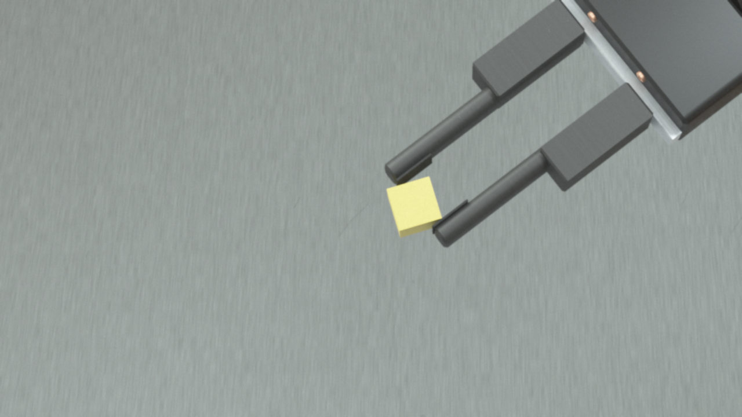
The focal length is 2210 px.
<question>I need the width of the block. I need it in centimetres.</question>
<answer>2 centimetres.</answer>
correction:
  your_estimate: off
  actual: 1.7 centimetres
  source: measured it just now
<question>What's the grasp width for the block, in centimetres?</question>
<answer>1.7 centimetres.</answer>
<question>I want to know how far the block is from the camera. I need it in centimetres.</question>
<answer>83 centimetres.</answer>
